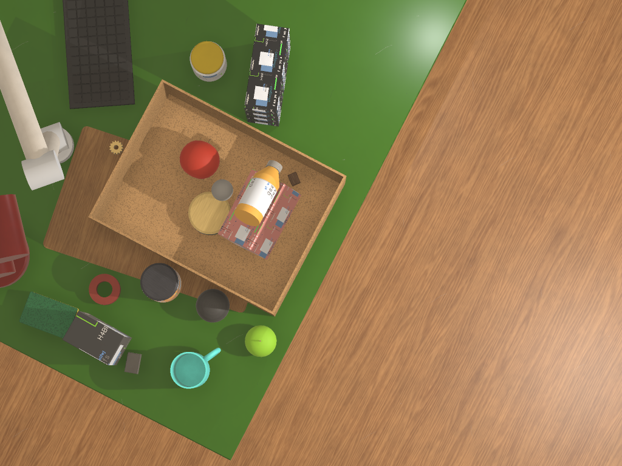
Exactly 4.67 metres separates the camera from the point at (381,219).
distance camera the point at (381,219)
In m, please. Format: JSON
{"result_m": 4.67}

